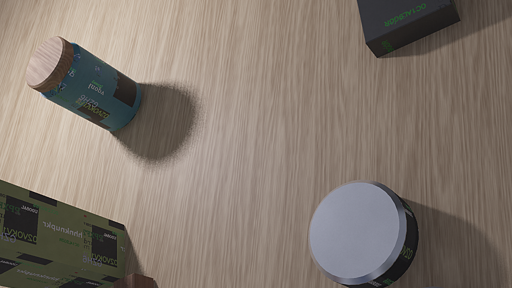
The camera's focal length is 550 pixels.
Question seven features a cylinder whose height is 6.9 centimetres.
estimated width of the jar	7 centimetres
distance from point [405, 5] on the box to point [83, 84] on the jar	36.8 centimetres
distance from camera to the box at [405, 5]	49.1 centimetres
